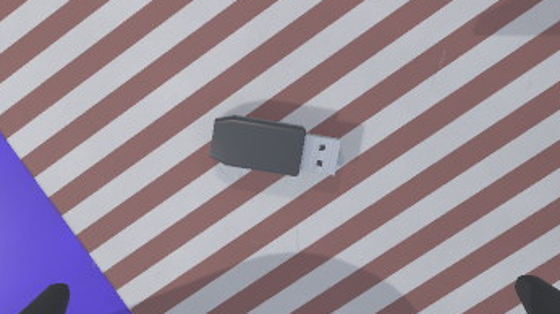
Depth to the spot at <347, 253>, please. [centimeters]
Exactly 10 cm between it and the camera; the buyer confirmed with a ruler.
10
